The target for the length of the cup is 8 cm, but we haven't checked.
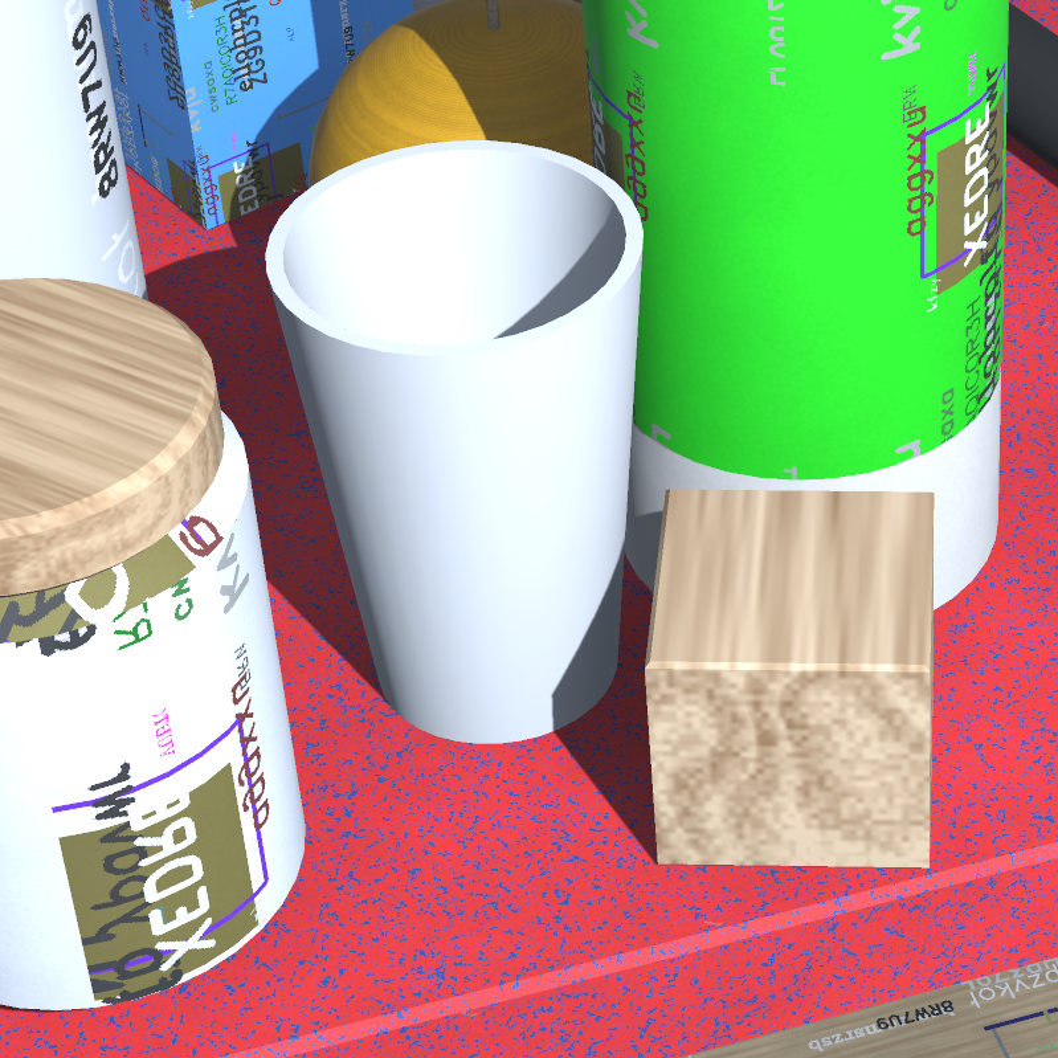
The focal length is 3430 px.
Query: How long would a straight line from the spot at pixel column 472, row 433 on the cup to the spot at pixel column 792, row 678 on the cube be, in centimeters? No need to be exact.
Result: 7
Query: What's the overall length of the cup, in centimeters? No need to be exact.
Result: 11
